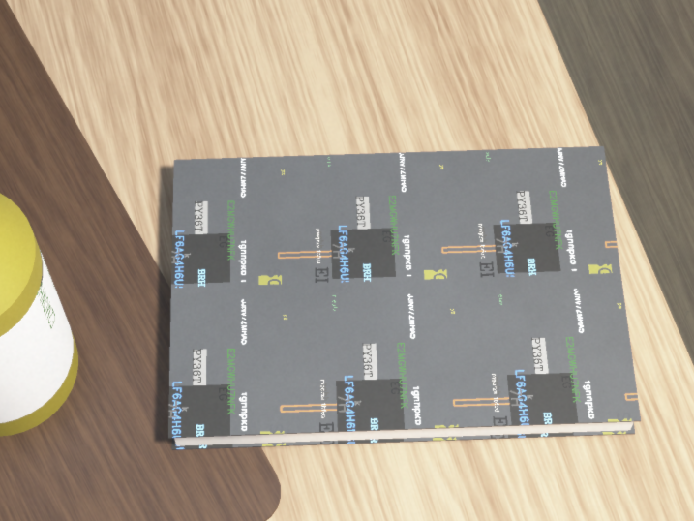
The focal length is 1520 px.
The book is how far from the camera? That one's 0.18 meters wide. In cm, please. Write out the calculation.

Real size = 18.0 cm (from the question)
Edges: (395, 153), (405, 442)
Size in pixels = √((405 − 395)² + (442 − 153)²) = 289 px
Distance = focal length × real size / size in pixels = 1520 × 18.0 / 289 = 94.7 cm
